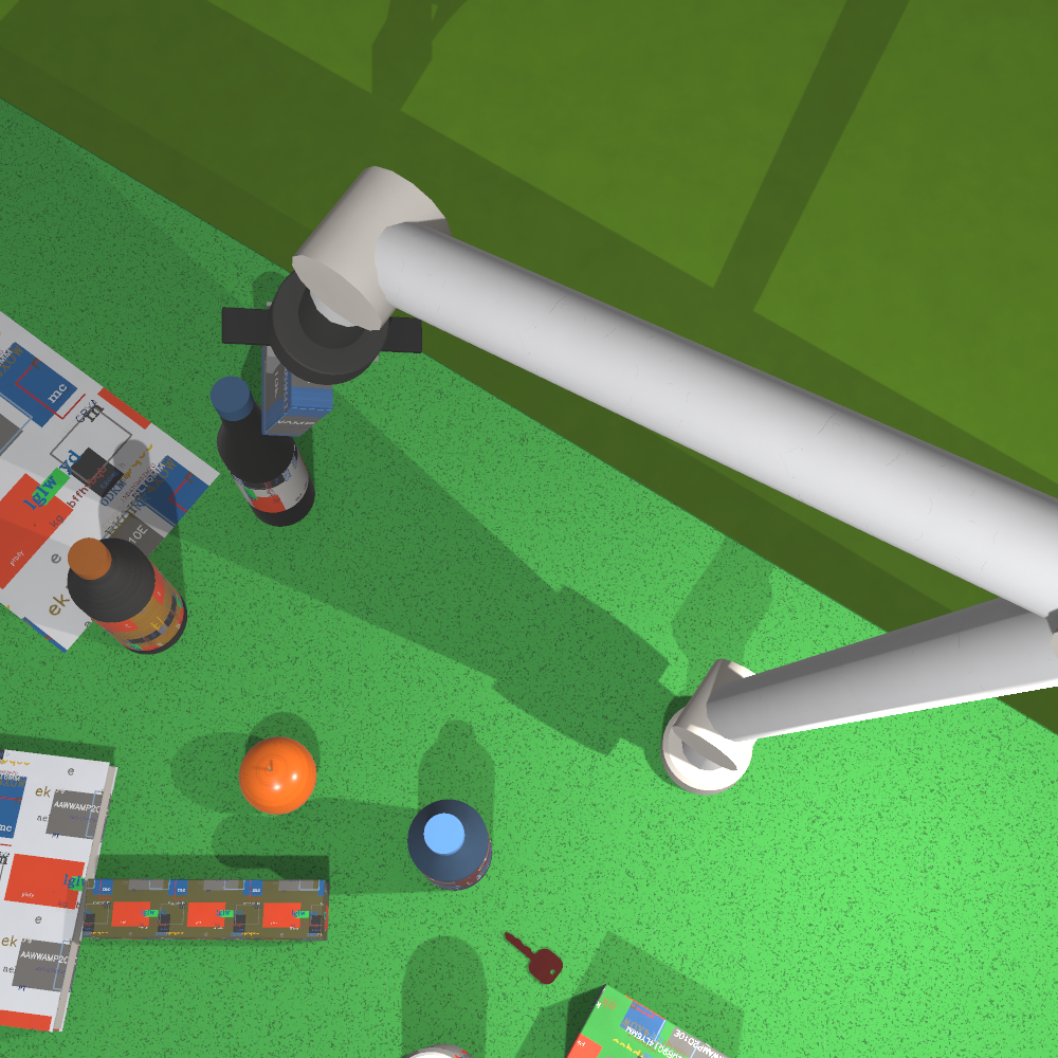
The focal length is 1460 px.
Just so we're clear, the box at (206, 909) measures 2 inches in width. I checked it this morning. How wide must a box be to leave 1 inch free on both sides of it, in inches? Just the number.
4
